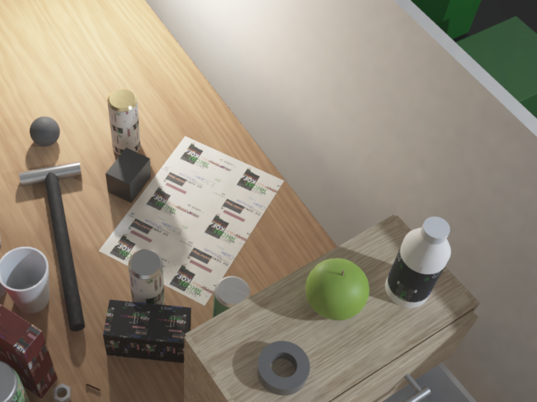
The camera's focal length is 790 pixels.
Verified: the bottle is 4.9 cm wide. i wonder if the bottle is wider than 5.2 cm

no

